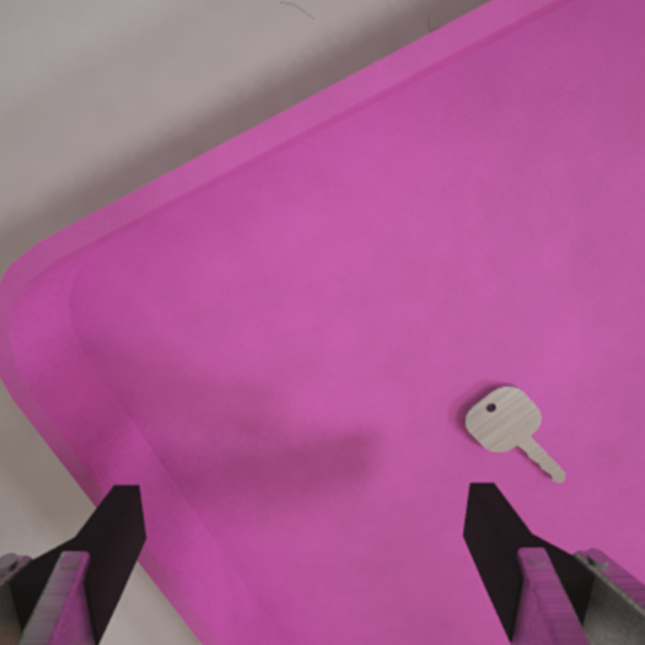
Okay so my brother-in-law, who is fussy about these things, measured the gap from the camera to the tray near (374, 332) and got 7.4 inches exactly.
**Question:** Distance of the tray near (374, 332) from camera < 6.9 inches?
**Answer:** Nope

